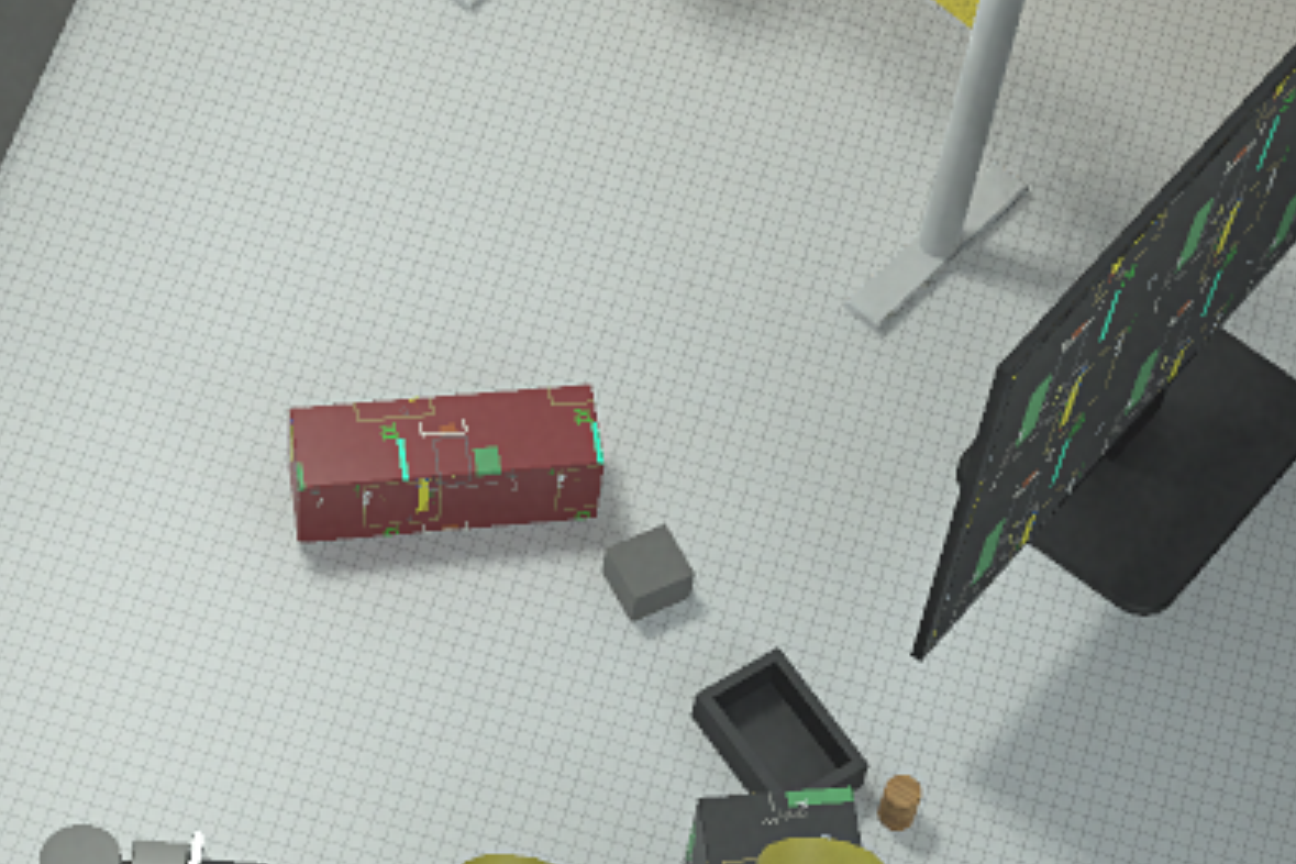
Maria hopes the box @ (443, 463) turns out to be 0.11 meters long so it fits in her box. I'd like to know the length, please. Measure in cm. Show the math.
Depth ~ 256.9 cm
Edges: (292, 475), (601, 450)
Apparent size = sqrt((601 - 292)**2 + (475 - 450)**2) = 310 px
Focal length ~ 4080 px
Physical size = depth * apparent size / focal length = 256.9 * 310 / 4080 = 19.5 cm
